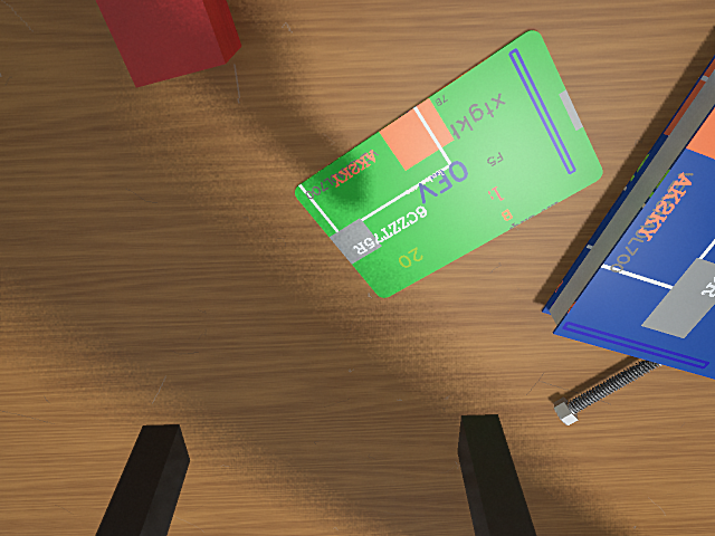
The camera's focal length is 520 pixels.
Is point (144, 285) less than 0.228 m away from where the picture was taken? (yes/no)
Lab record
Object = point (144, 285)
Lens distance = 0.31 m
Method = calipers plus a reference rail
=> No
